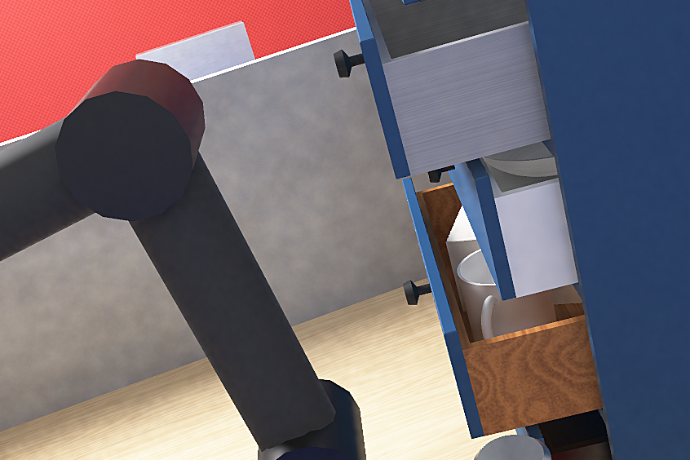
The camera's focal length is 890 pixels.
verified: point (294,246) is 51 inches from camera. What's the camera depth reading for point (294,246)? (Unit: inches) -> It's 51 inches, as stated.
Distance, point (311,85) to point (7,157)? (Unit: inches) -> I get 26 inches.
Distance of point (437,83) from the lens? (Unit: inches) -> 26 inches from the camera.
